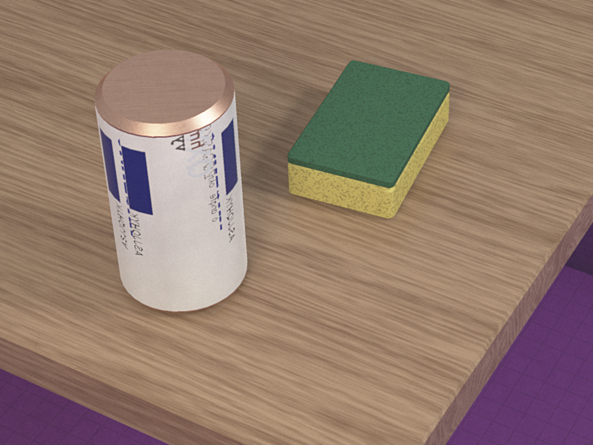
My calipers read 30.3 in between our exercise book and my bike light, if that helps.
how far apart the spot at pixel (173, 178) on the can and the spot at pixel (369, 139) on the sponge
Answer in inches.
6.1
